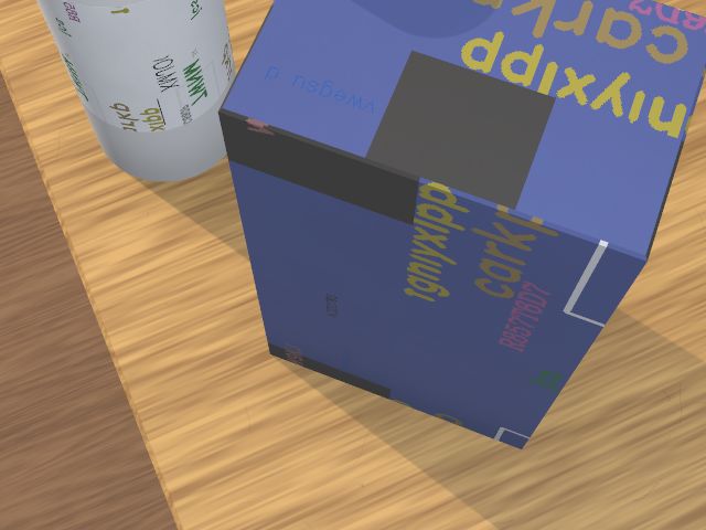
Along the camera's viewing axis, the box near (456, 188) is 23 centimeters out.
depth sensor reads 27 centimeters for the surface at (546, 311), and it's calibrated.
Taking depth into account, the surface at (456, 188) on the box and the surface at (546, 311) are 5 centimeters apart.
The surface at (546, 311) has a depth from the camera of 27 centimeters.
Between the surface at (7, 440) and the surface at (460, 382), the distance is 112 centimeters.
